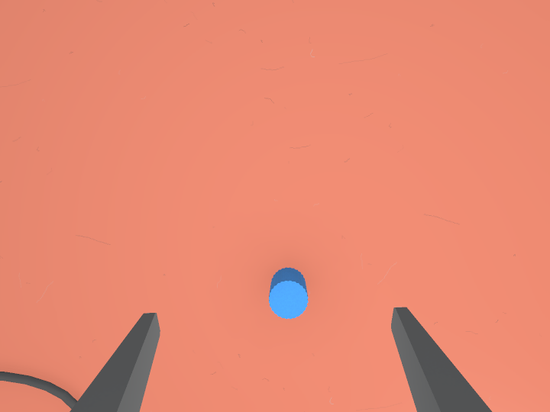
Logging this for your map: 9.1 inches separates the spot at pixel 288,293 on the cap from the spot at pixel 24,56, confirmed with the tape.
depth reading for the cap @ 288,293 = 9.7 inches
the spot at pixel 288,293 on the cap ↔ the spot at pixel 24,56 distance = 9.1 inches
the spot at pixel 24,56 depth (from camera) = 10.8 inches
